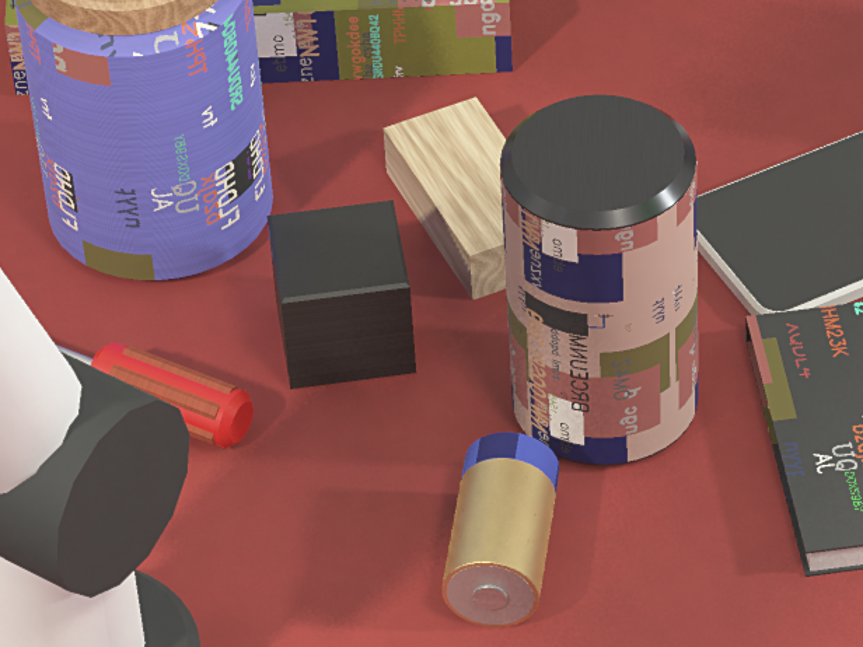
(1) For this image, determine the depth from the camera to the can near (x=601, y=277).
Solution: 1.45 metres
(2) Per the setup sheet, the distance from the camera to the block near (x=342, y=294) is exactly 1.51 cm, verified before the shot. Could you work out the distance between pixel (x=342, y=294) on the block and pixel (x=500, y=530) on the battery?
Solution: 0.12 metres
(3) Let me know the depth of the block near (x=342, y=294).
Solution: That 1.51 cm doesn't fit this picture. I'd estimate 1.51 metres.
